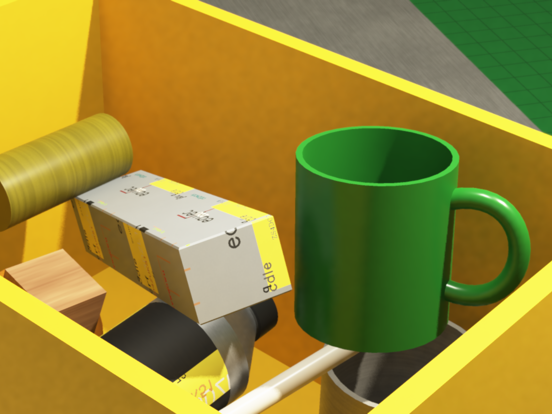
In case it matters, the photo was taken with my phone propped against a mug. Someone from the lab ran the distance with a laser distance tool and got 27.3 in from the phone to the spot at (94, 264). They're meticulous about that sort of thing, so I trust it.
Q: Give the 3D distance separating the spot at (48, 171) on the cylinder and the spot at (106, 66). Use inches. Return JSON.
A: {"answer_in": 4.2}
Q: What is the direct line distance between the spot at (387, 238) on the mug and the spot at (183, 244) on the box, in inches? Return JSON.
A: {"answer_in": 2.9}
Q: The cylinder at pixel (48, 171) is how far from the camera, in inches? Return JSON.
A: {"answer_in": 21.5}
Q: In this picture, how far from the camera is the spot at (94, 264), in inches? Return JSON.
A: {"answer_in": 27.3}
